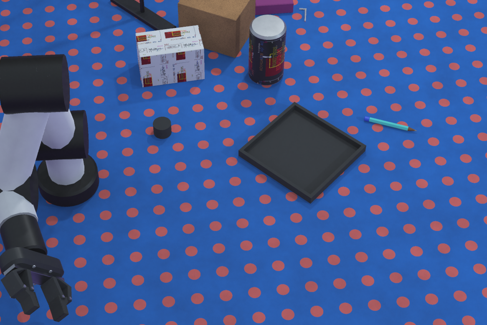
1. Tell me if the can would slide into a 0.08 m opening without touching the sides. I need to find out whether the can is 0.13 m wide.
yes
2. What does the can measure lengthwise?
about 0.13 m
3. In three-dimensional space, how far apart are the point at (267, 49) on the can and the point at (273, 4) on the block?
about 0.22 m
